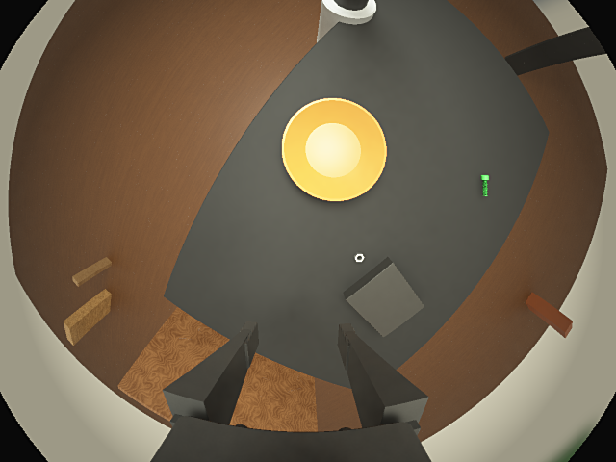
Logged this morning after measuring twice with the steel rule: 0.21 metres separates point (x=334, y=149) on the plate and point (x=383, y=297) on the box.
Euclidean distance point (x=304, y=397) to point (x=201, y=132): 1.172 metres
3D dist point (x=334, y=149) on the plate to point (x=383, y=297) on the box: 0.21 metres
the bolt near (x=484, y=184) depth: 0.256 metres
